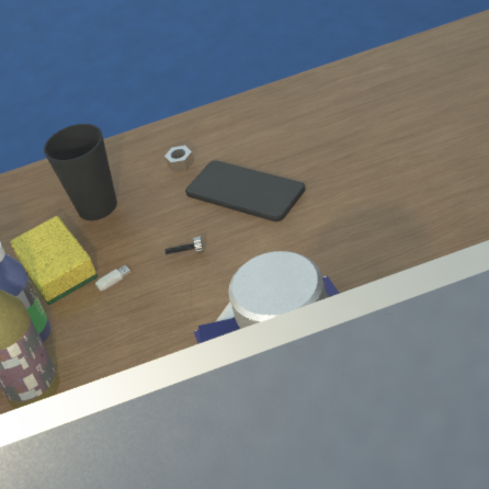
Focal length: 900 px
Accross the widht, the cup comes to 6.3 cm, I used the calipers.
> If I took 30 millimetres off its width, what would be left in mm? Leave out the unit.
33
